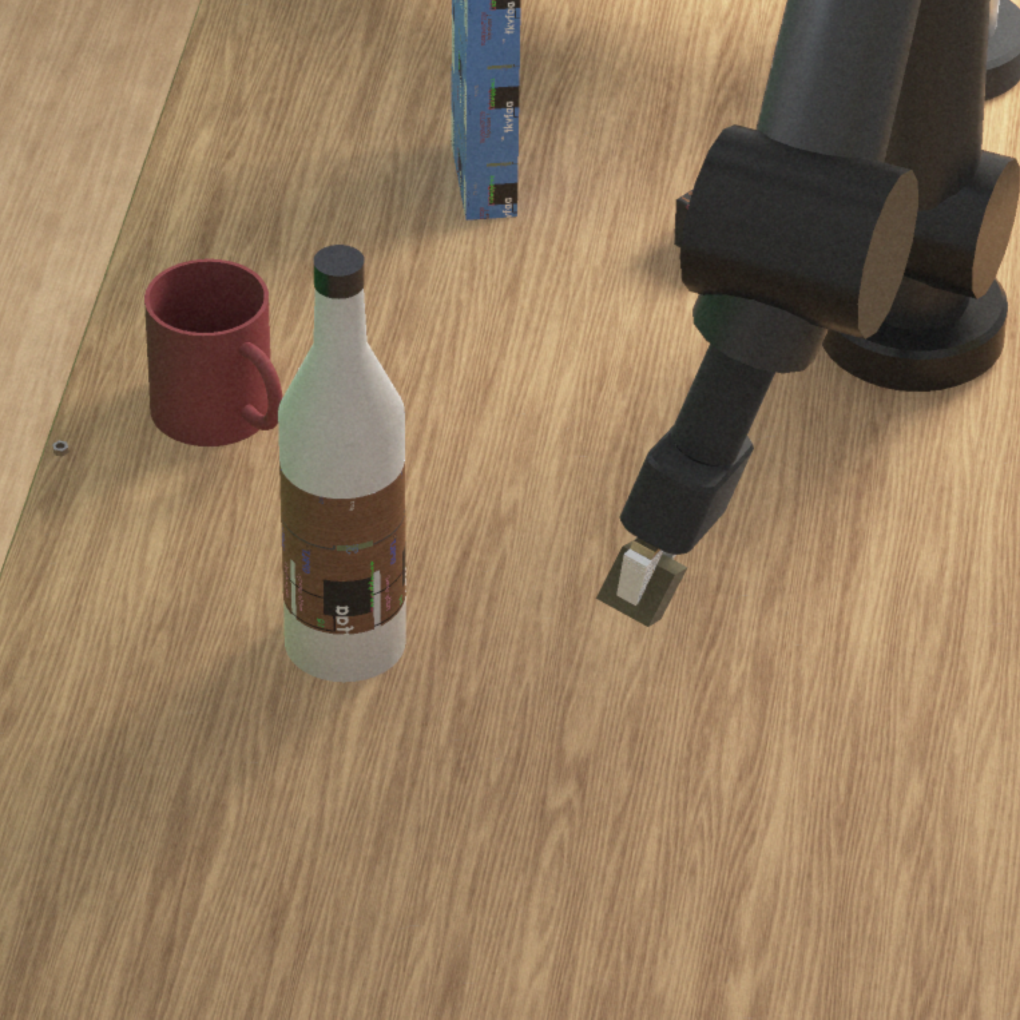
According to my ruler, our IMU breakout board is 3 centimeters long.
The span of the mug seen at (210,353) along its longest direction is 12 centimeters.
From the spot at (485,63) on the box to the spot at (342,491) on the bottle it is 48 centimeters.
